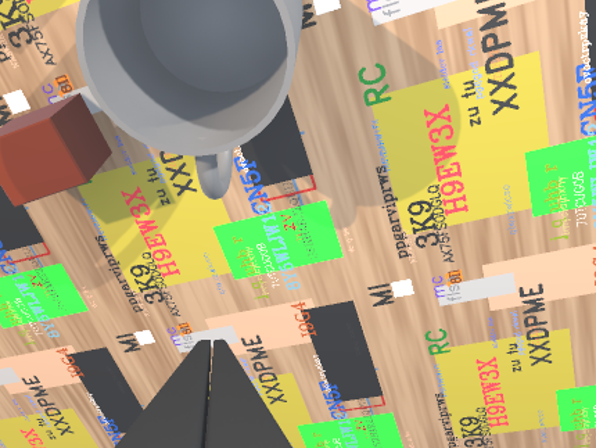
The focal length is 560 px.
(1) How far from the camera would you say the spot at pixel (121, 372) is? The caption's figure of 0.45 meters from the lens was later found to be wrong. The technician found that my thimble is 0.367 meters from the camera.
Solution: The camera is 0.419 meters from the spot at pixel (121, 372).
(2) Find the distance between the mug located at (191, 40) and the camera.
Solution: Close to 0.285 meters.
